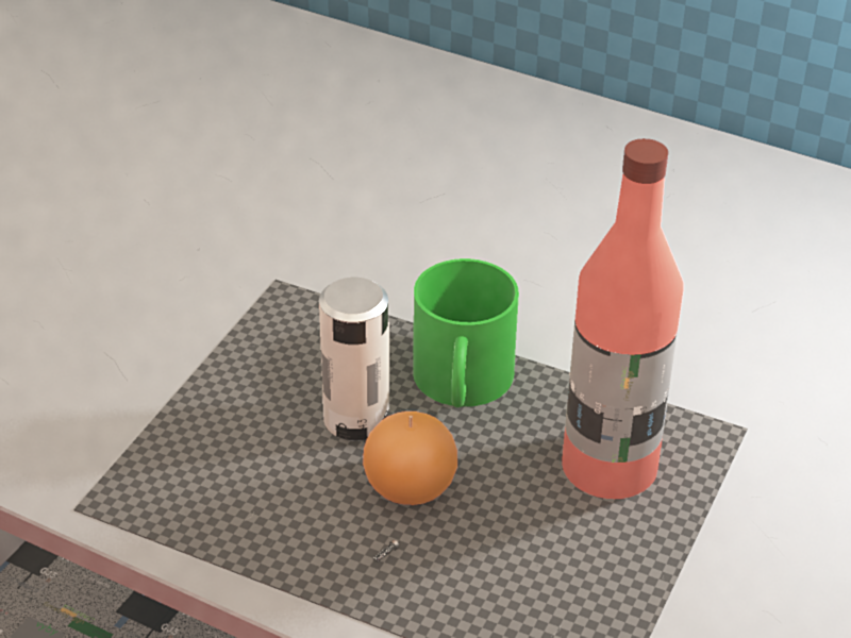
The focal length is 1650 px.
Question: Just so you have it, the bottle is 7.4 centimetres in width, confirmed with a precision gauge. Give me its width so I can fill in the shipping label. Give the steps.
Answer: Actual size = 7.4 cm (given)
No estimate is needed, so the answer is 7.4 cm.
